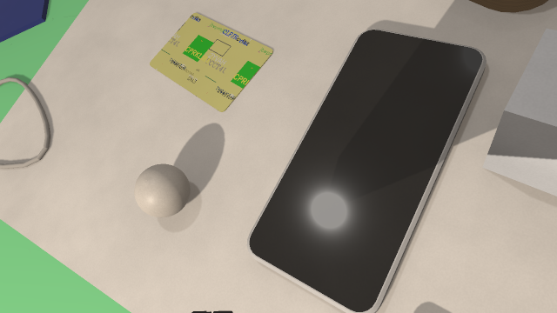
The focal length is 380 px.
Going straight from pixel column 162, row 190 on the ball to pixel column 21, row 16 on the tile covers 11.8 inches.
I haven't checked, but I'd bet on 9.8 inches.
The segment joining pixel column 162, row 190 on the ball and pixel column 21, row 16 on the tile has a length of 11.8 inches.
